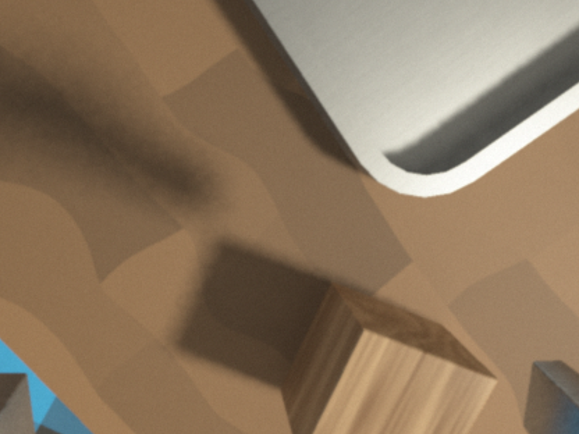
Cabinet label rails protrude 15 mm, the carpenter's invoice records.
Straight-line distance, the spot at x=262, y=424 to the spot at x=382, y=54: 116 mm.
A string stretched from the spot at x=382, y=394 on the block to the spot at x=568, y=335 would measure 81 mm.
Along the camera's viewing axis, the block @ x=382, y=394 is 154 mm out.
